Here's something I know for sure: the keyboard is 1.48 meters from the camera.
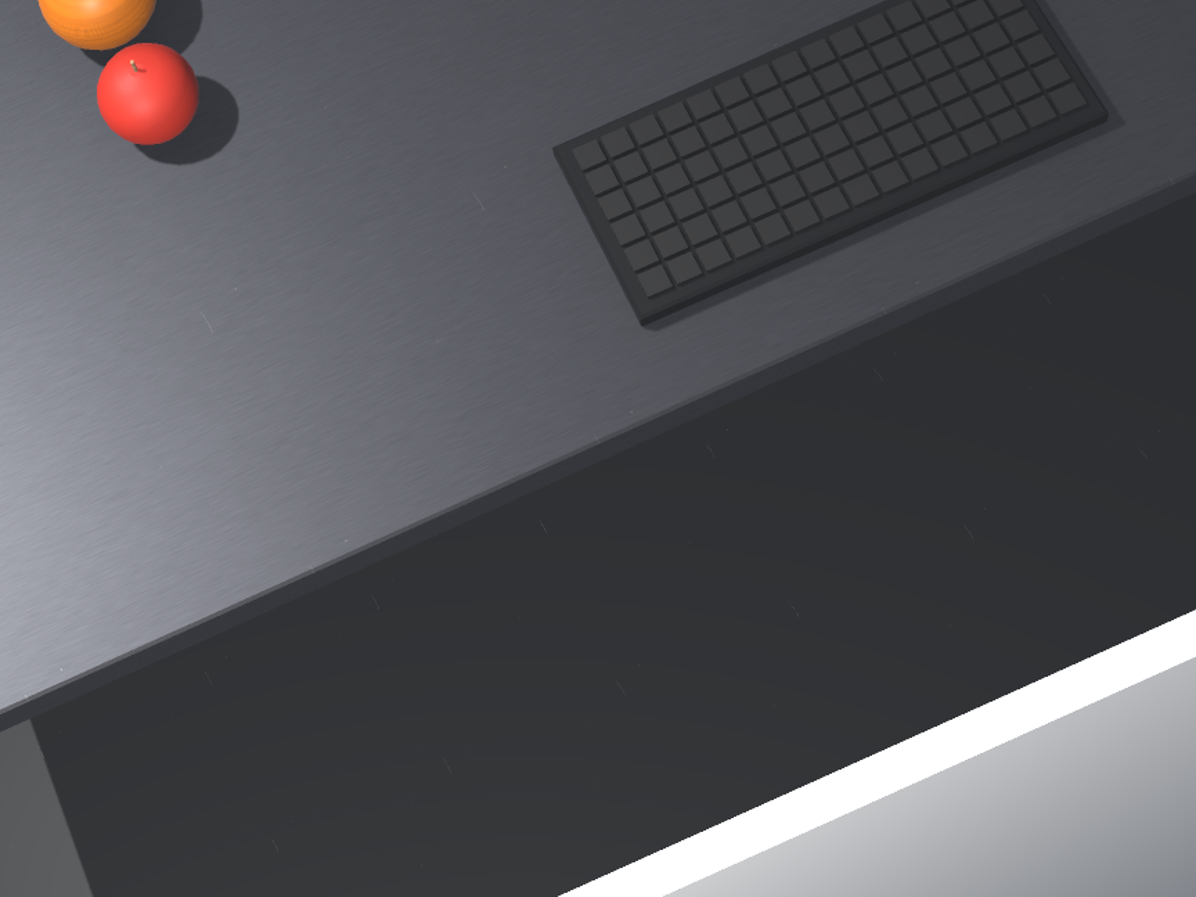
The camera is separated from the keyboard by 1.48 meters.
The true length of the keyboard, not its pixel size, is 0.31 meters.
